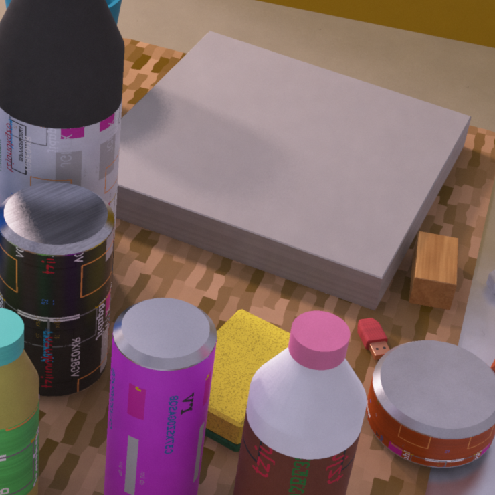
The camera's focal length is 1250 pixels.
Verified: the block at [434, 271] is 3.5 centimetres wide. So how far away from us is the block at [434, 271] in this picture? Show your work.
Physical size ≈ 3.5 cm (from the question)
Endpoints: (412, 267), (456, 274)
Size in pixels = √((456 - 412)² + (274 - 267)²) = 45 px
Depth = focal length · physical size / size in pixels = 1250 · 3.5 / 45 = 97.2 cm
